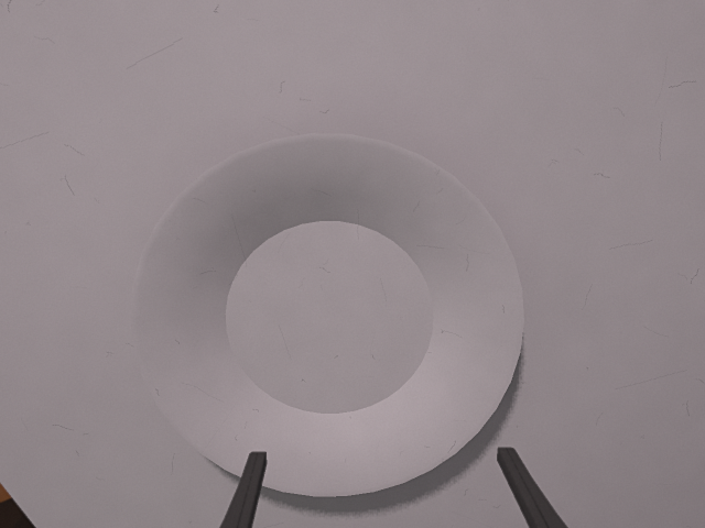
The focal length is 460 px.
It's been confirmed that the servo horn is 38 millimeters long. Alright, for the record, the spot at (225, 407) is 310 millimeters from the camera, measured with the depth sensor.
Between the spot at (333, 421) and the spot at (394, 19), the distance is 259 millimeters.
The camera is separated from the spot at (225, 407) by 310 millimeters.
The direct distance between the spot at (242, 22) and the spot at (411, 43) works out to 96 millimeters.
